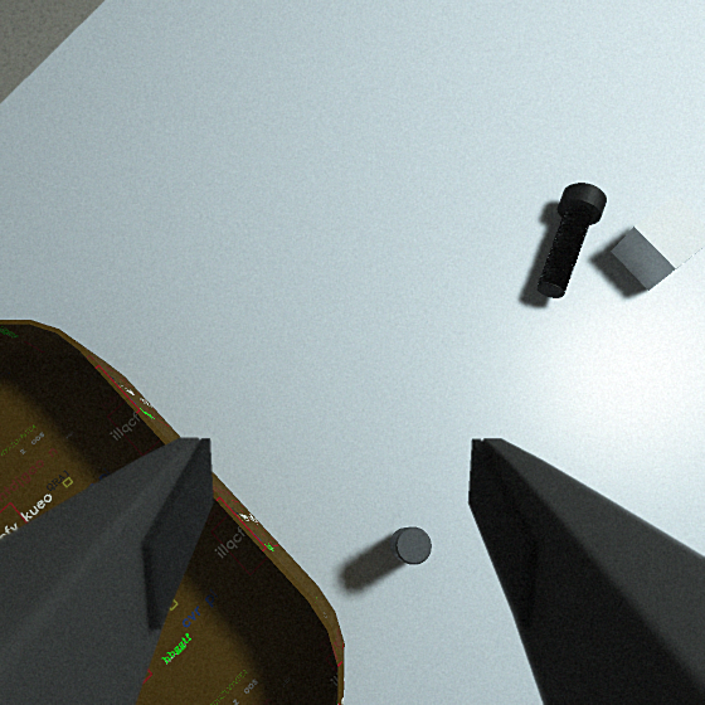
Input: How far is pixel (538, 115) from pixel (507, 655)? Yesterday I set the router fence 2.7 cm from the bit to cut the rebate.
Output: About 31.1 cm, straight-line.
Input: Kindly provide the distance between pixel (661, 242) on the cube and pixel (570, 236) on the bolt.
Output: Somewhere around 4.6 cm.
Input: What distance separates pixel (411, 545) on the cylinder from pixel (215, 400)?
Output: roughly 13.2 cm
